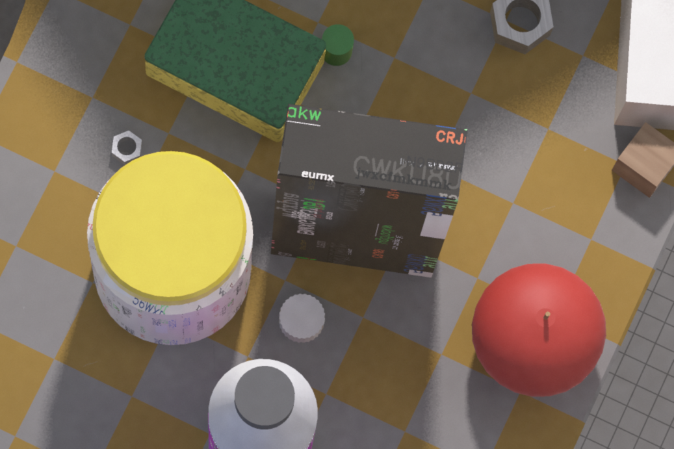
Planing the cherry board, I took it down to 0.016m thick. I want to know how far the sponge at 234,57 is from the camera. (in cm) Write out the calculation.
True size ~ 6.3 cm
Opposite edges: (209, 106), (260, 8)
Size in pixels = sqrt((260 - 209)**2 + (106 - 8)**2) = 110 px
Focal length ~ 2850 px
Depth = focal length * true size / size in pixels = 2850 * 6.3 / 110 = 163.2 cm
